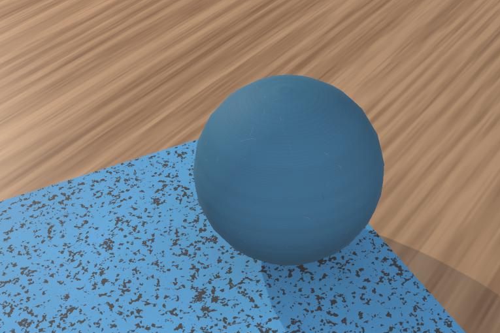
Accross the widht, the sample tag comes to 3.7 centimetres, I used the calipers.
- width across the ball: 5.3 centimetres
